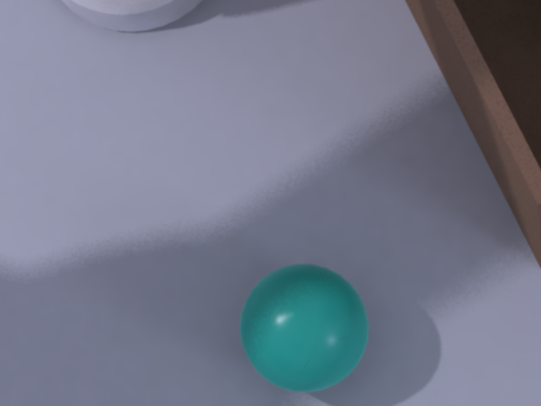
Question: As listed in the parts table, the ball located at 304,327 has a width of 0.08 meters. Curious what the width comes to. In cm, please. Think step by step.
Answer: Actual size ≈ 8.0 cm (from the question)
No estimate is needed, so the answer is 8.0 cm.
